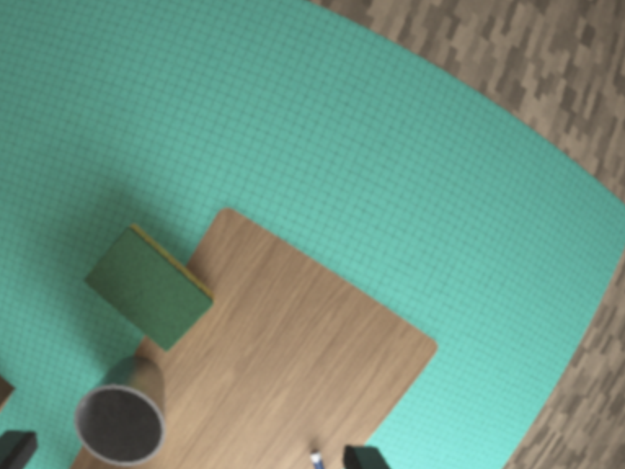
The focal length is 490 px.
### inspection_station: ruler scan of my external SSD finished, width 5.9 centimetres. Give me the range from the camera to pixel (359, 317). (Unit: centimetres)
45.7 centimeters

